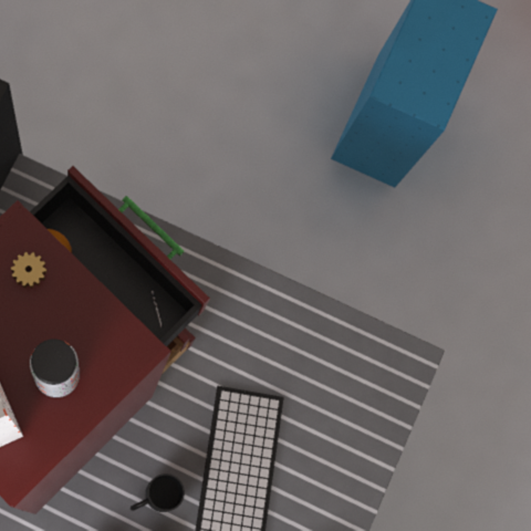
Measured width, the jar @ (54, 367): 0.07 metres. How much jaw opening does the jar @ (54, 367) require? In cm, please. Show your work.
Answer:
True span ≈ 7.0 cm, as given
Answer: 7.0 cm
